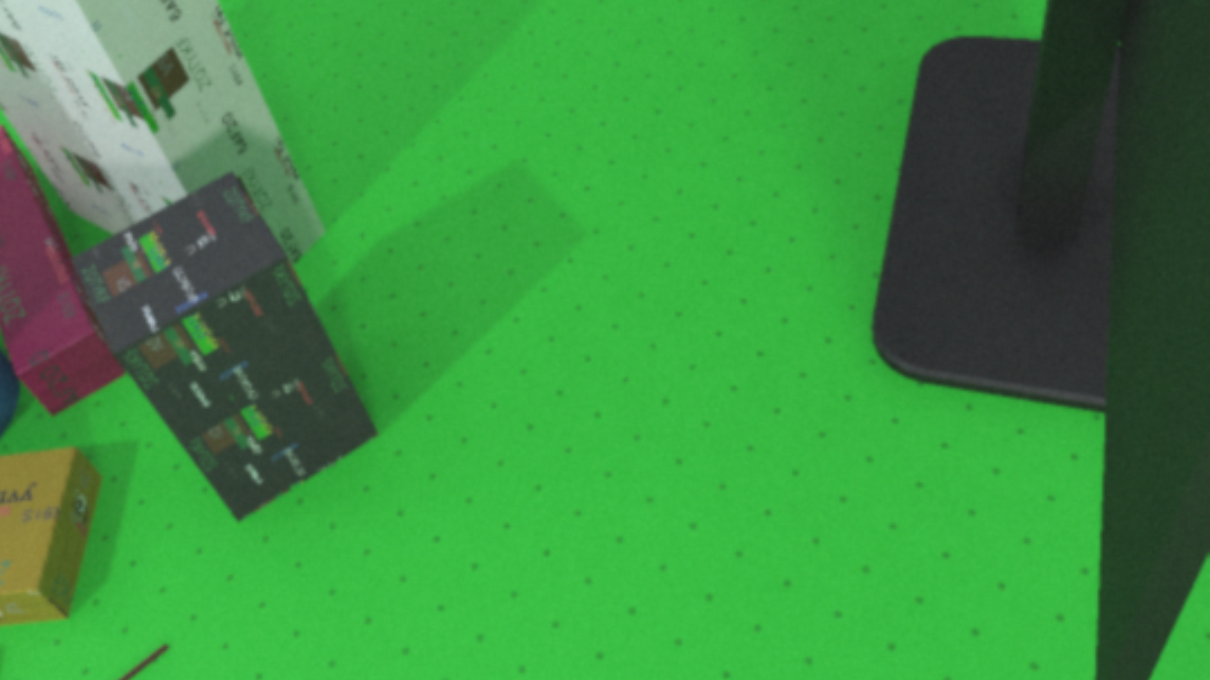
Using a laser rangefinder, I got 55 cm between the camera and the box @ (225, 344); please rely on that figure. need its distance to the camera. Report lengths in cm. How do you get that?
Distance ~ 55.0 cm (as stated)
So the depth is 55.0 cm.
